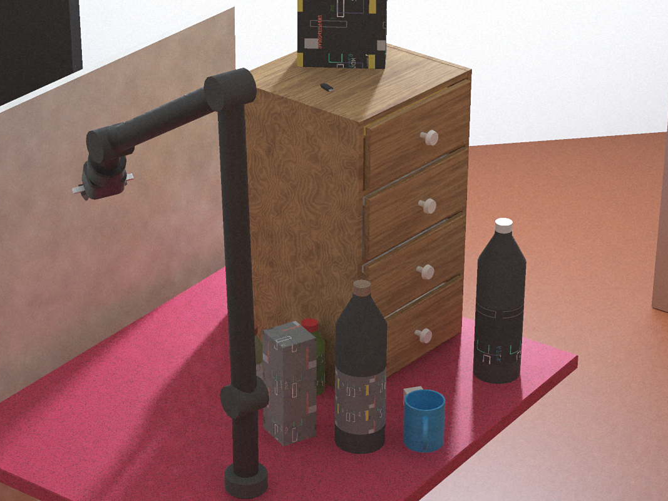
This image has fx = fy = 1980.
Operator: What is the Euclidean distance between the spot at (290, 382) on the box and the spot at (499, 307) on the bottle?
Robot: About 0.43 metres
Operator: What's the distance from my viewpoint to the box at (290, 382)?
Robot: About 3.4 metres
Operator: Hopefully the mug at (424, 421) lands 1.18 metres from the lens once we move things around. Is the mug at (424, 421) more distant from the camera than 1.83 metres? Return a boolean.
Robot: True
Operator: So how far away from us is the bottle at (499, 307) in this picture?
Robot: About 3.58 metres
